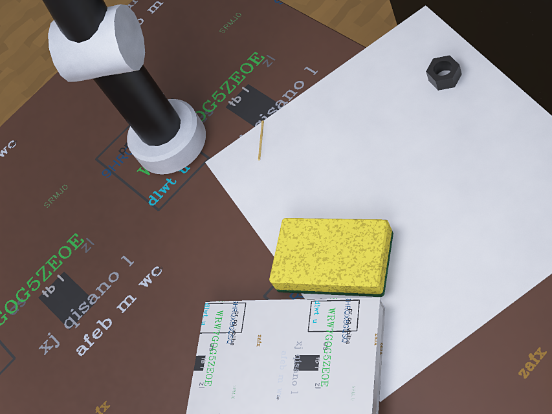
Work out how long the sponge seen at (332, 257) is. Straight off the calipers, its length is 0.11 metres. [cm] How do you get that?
Real span = 11.0 cm (from the question)
There's nothing to calculate: the length is 11.0 cm.
